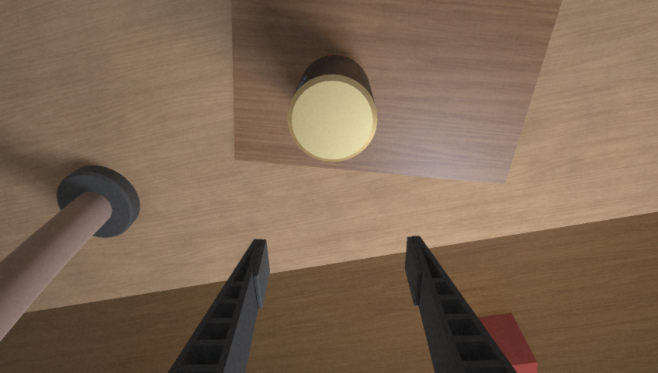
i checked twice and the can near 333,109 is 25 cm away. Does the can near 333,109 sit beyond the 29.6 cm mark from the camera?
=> nope
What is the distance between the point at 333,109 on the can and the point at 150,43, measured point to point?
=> 17.2 cm
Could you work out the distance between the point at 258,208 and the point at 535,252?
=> 90.2 cm
